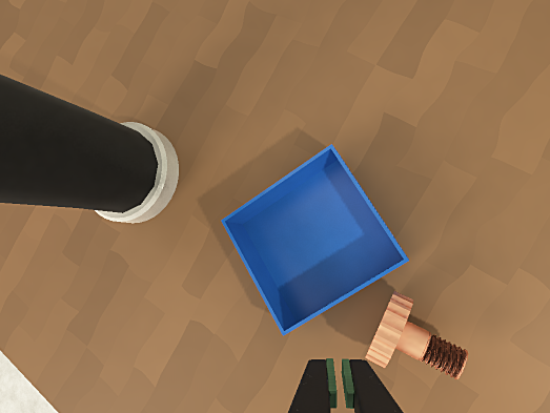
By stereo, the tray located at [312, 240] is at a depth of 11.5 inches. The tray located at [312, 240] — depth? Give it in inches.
11.5 inches

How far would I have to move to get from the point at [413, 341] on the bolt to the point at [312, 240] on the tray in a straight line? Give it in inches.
approximately 4 inches

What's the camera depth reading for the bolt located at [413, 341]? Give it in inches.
approximately 9.1 inches

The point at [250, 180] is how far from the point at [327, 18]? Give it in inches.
approximately 5.9 inches

